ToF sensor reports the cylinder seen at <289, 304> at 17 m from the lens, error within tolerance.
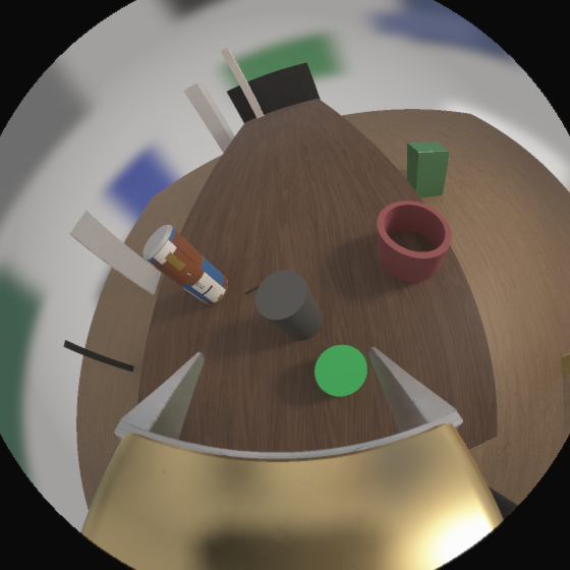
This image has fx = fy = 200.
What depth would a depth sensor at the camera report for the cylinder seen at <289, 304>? 17 m can't be right. It looks like about 16.7cm.
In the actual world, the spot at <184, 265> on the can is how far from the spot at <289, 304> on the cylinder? Roughly 14.4cm.
